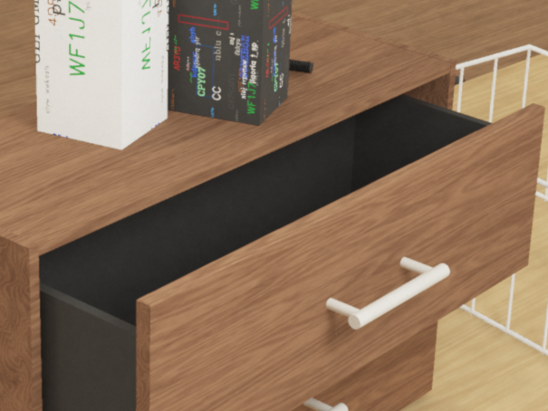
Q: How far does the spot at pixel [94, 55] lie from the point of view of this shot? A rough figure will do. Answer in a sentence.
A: The spot at pixel [94, 55] sits about 1.29 metres away.
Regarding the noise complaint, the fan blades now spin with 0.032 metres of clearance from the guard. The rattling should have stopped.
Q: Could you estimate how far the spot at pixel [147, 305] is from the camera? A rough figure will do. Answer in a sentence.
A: The camera is 1.12 metres from the spot at pixel [147, 305].
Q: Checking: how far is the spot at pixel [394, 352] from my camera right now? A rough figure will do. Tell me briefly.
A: Somewhere near 1.55 metres.
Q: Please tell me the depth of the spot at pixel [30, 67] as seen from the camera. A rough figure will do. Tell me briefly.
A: Estimated at 4.28 metres.
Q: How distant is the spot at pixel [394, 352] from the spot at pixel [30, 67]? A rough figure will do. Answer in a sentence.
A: It's about 2.85 metres.
